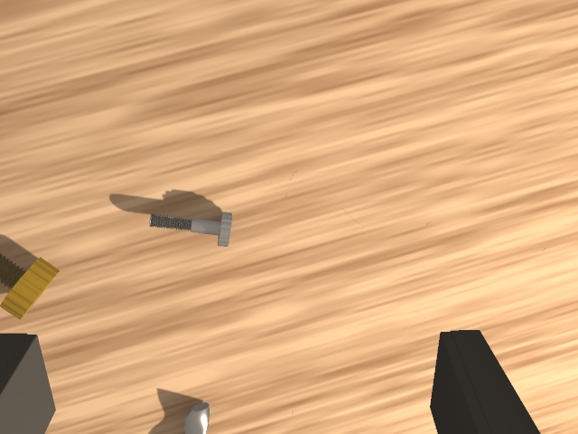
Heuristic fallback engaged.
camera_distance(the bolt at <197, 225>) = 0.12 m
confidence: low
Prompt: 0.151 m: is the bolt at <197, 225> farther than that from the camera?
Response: Yes.

